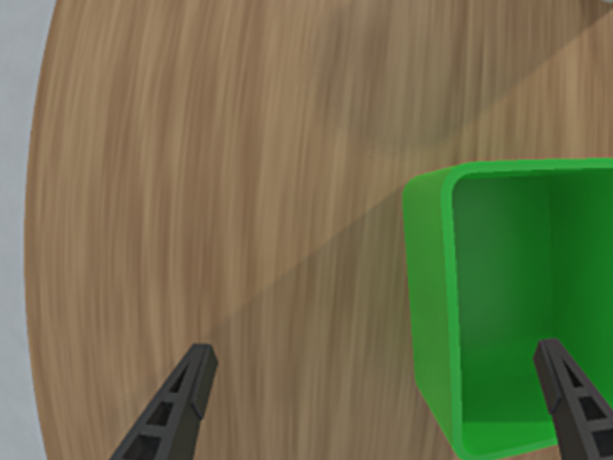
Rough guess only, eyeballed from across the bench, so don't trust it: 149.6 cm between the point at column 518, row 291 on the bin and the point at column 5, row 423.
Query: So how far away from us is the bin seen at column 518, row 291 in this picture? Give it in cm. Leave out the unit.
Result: 23.8
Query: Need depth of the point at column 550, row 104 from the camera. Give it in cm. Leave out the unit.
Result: 23.5
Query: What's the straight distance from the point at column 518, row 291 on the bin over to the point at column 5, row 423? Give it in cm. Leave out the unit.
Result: 150.2
